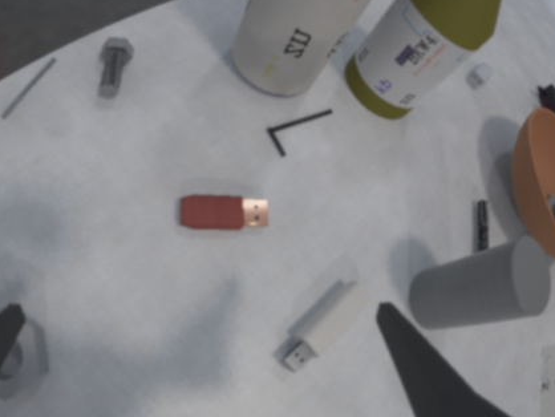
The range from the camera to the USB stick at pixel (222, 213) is 0.16 metres.
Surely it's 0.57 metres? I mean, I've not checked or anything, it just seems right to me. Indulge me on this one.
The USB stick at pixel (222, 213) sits 0.16 metres from the camera.
